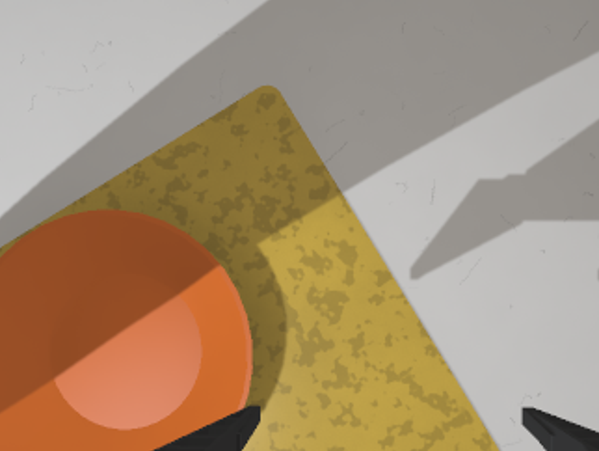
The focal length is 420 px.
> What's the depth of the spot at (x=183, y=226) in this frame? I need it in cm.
approximately 26.4 cm
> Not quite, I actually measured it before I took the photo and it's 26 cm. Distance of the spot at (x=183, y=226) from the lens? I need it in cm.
26 cm
